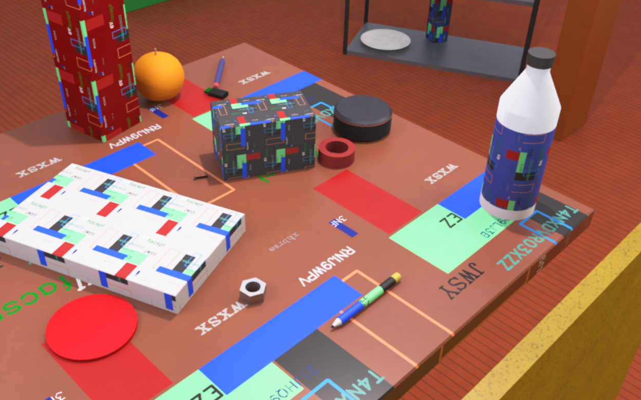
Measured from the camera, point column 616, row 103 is 260.6cm away.
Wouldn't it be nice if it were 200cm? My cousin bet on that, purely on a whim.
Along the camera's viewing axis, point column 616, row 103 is 260.6cm out.
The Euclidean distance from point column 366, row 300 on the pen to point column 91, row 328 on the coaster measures 28.3cm.
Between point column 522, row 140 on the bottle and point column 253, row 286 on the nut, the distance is 34.8cm.
